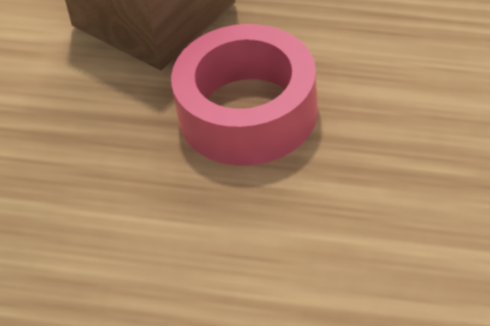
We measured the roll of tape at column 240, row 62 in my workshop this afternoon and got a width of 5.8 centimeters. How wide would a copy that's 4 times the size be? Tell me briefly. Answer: That would be 23.2 centimeters.
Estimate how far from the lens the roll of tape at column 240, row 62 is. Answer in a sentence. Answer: The distance between the lens and the roll of tape at column 240, row 62 is 53.3 centimeters.
